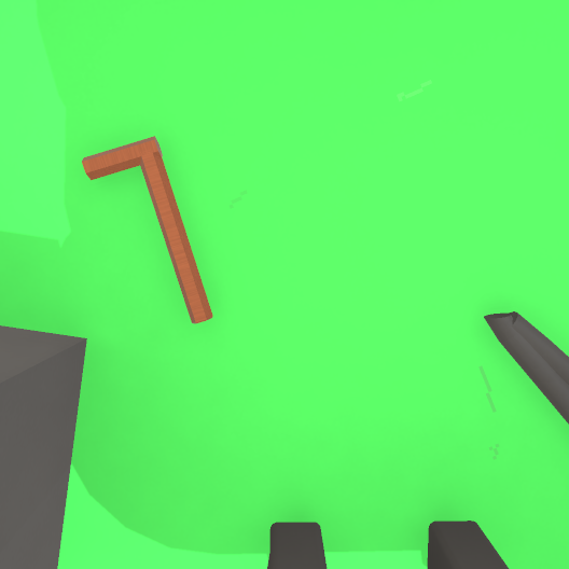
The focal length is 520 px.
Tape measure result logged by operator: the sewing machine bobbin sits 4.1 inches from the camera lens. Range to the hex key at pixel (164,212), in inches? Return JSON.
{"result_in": 3.6}
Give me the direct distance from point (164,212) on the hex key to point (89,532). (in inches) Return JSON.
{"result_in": 2.5}
